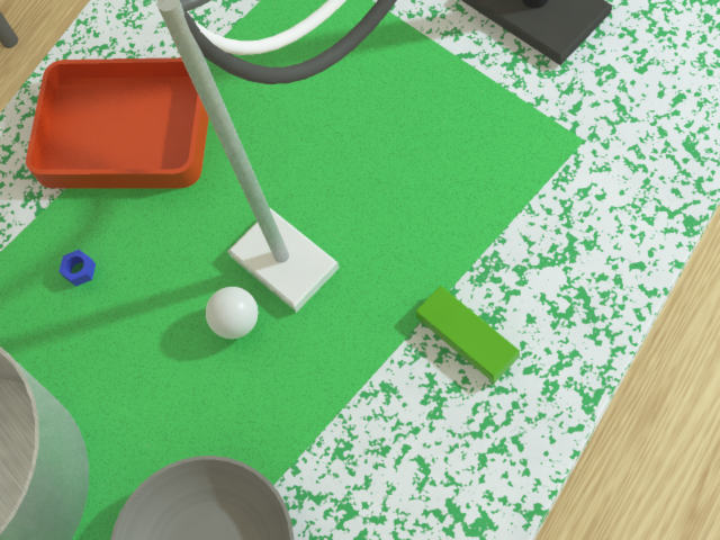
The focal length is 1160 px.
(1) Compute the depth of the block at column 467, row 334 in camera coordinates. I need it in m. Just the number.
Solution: 0.924
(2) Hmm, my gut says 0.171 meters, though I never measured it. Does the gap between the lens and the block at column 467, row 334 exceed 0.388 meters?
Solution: Yes.
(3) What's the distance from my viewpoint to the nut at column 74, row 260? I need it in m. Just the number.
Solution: 1.008
